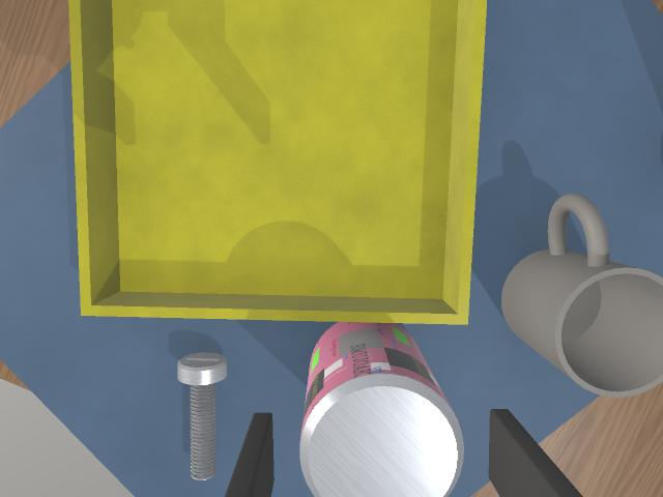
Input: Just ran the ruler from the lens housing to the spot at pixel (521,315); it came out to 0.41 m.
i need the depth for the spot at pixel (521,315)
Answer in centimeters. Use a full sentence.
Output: The distance between the lens and the spot at pixel (521,315) is 41 cm.
